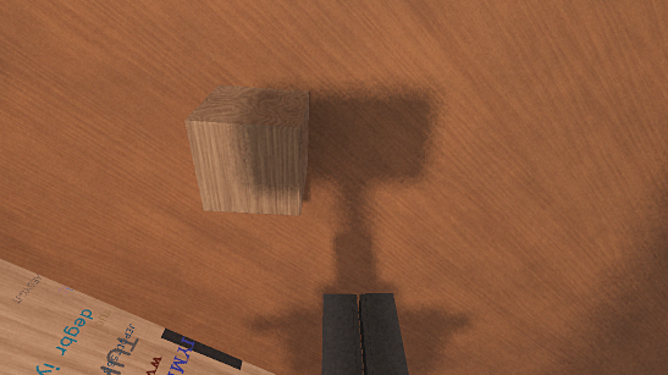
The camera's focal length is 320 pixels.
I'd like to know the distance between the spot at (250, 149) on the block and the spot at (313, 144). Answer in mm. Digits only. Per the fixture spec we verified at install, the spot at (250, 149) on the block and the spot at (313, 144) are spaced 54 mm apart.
54
